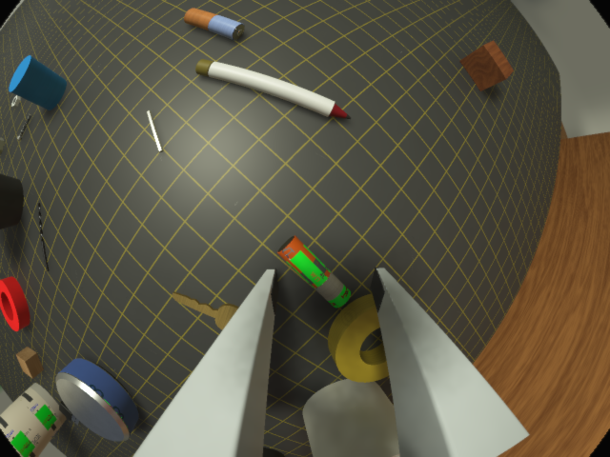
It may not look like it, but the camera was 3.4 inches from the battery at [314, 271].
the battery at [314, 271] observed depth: 3.4 inches.
